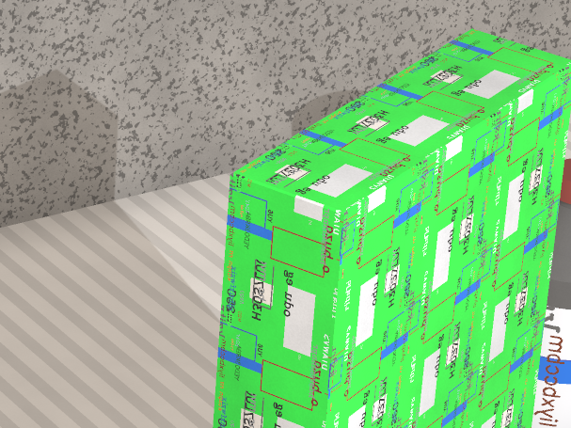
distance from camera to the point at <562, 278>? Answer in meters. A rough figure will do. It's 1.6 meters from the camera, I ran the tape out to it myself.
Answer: 1.6 meters
